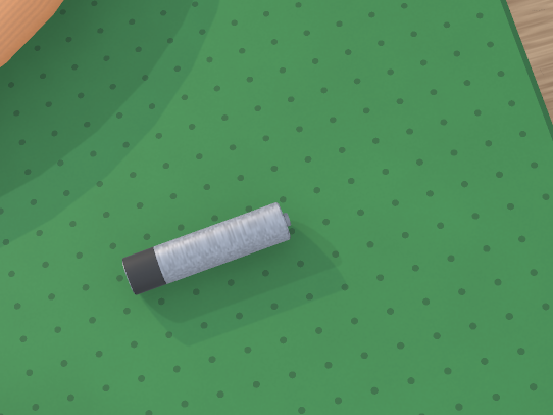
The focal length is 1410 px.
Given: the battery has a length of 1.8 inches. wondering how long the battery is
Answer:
1.8 inches
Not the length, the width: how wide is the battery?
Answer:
0.4 inches
